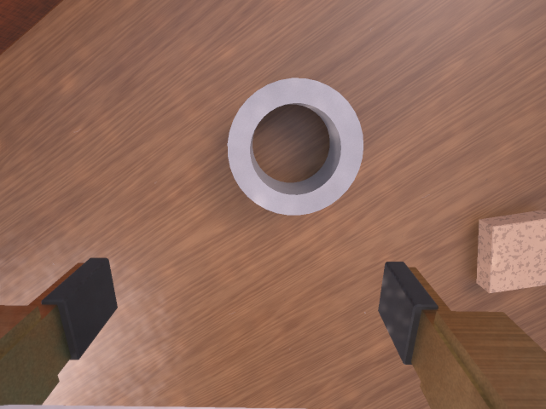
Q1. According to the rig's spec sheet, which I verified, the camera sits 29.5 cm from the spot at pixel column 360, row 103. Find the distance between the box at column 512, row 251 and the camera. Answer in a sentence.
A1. The distance from the camera to the box at column 512, row 251 is 31.8 cm.

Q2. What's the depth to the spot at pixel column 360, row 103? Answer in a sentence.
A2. Relative to the camera, the spot at pixel column 360, row 103 sits at a depth of 29.5 cm.

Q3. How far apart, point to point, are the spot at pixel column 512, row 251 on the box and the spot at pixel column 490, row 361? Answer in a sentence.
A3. As the crow flies, the spot at pixel column 512, row 251 on the box to the spot at pixel column 490, row 361 is 31.6 cm.

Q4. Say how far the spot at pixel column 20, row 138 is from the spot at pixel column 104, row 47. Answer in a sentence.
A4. Between the spot at pixel column 20, row 138 and the spot at pixel column 104, row 47, the distance is 12.2 cm.

